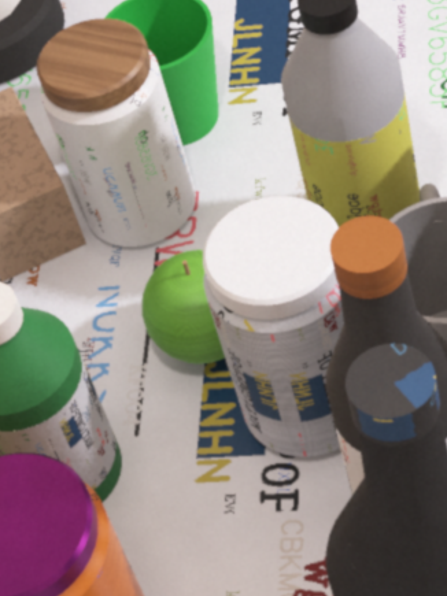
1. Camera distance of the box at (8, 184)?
100.9 centimeters.
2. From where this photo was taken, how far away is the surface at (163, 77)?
102 centimeters.
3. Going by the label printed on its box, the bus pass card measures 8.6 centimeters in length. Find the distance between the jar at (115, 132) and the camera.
95.2 centimeters.
